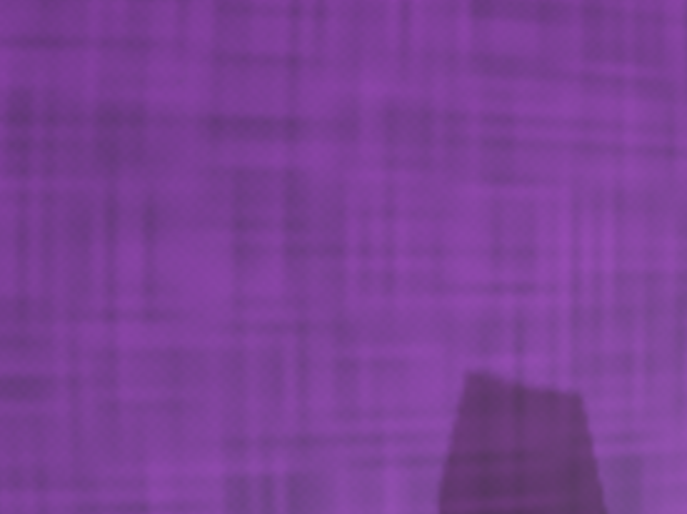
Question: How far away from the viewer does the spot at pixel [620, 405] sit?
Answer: 22.7 centimeters

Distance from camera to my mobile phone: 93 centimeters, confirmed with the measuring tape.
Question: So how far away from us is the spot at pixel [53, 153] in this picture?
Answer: 20.8 centimeters

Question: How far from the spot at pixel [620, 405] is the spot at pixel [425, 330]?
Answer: 4.9 centimeters

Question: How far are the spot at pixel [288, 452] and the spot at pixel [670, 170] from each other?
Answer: 10.6 centimeters

